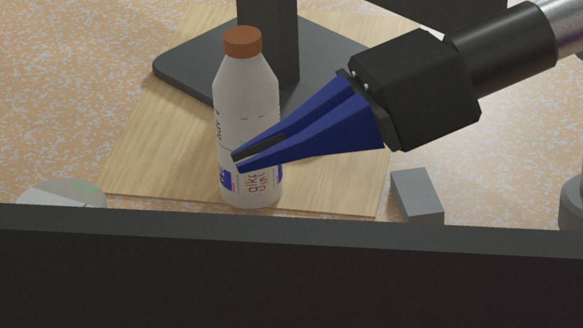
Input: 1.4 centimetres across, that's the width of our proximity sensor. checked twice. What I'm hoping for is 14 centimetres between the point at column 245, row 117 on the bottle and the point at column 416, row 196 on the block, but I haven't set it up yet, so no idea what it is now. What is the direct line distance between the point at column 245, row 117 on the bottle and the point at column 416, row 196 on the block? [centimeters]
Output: 16
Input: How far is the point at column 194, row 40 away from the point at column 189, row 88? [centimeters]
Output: 9
